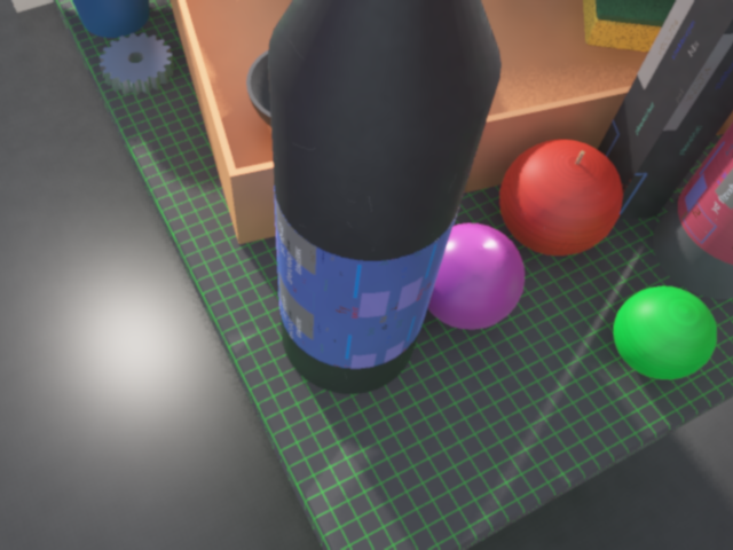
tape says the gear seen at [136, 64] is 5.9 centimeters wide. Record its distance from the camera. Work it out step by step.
True span ≈ 5.9 cm (your figure)
Endpoints: (100, 64), (173, 64)
Apparent span = 173 - 100 = 73 px
Focal length ≈ 710 px
Distance from the camera = focal length × true span / apparent span = 710 × 5.9 / 73 = 57.4 cm
